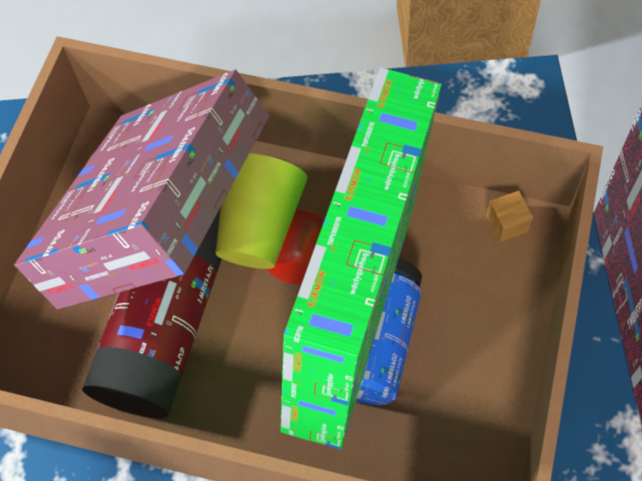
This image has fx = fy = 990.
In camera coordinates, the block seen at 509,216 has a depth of 106 centimeters.
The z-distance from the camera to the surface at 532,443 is 96 centimeters.
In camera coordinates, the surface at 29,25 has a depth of 209 centimeters.
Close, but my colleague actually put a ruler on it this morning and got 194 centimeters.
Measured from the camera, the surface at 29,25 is 194 centimeters away.
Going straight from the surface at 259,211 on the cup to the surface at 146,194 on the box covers 13 centimeters.
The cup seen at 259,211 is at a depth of 89 centimeters.
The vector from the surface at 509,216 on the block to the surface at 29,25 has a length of 128 centimeters.
